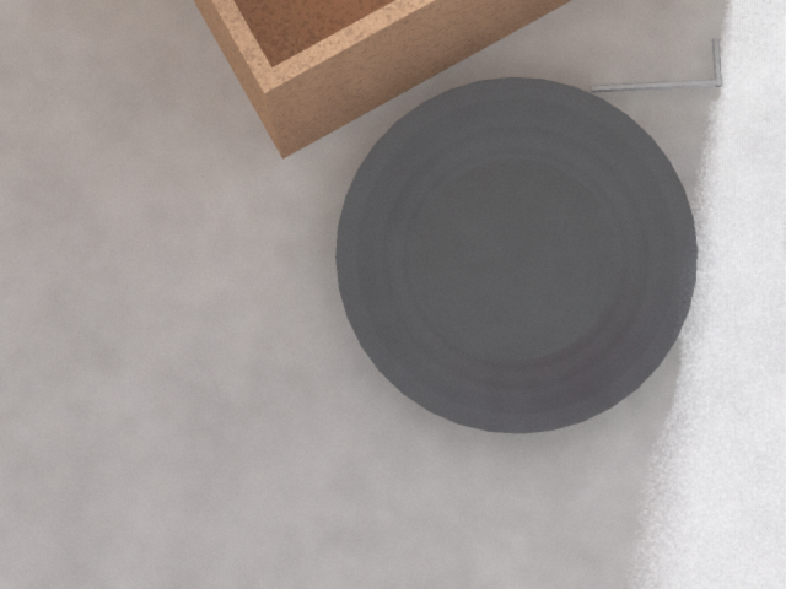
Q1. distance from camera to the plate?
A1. 1.57 m, roughly.

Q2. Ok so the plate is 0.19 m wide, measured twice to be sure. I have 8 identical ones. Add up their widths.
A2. It works out to 1.52 m.

